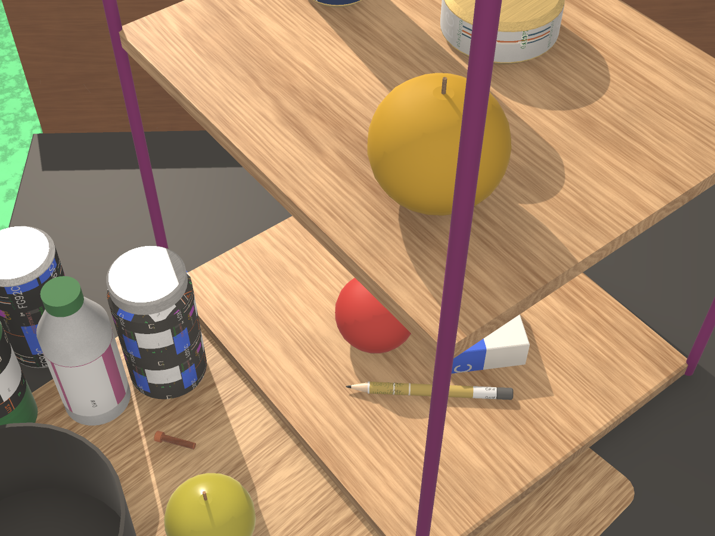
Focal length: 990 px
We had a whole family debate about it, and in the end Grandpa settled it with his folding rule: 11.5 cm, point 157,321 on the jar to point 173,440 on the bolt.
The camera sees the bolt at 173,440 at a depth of 82.9 cm.
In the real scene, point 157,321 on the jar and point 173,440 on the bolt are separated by 11.5 cm, point to point.
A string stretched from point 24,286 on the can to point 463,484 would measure 38.7 cm.
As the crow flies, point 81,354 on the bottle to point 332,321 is 23.3 cm.
